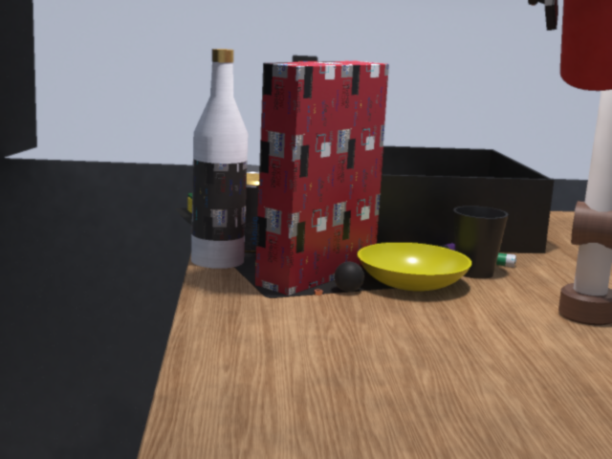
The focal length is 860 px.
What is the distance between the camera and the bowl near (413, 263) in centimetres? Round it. 124 centimeters
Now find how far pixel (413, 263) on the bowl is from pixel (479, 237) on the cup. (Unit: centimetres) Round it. 10 centimeters
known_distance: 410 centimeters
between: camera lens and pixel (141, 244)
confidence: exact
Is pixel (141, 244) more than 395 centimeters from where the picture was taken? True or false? True
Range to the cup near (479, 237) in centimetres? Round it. 126 centimeters
